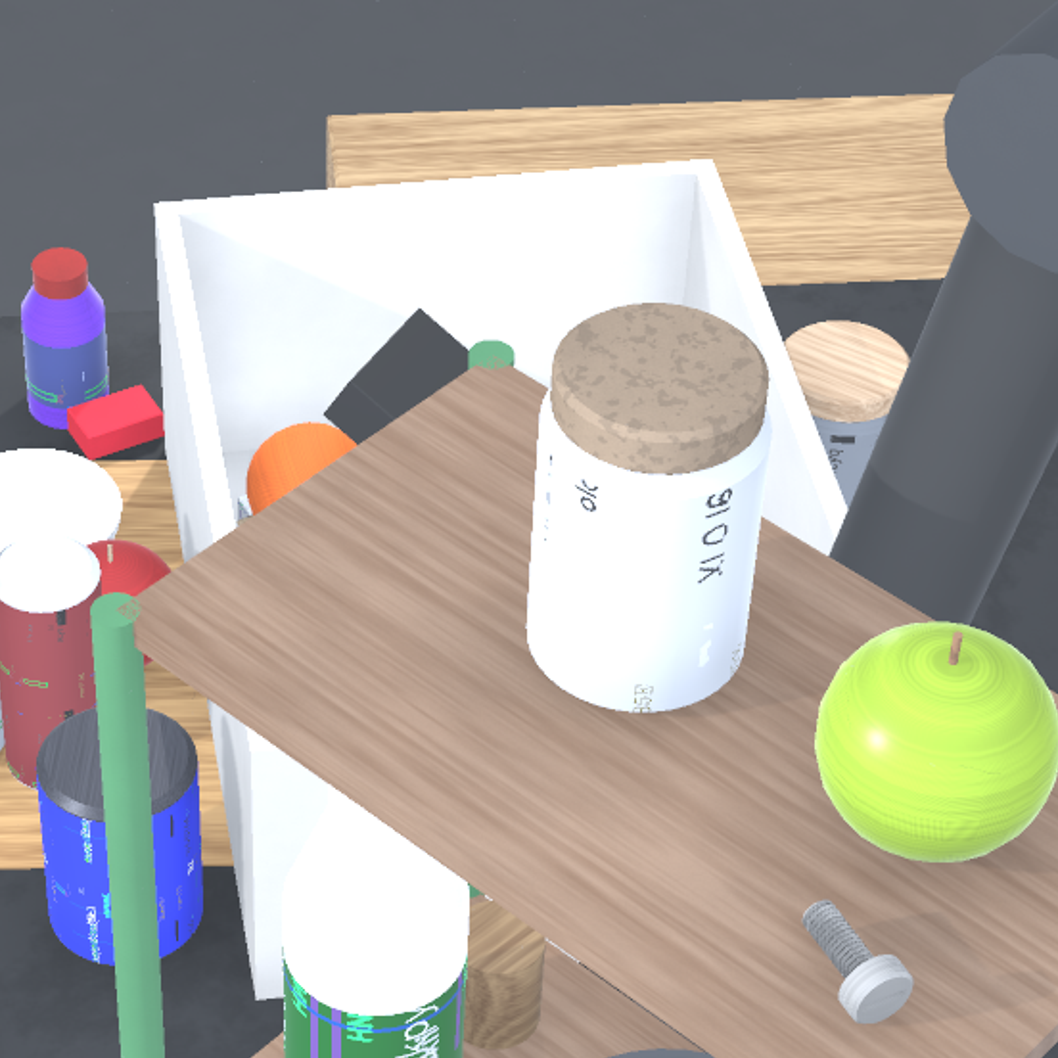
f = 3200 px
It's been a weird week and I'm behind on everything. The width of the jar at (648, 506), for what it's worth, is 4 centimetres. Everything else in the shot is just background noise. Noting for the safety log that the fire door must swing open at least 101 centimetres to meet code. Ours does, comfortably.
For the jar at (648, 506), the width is 4 centimetres.
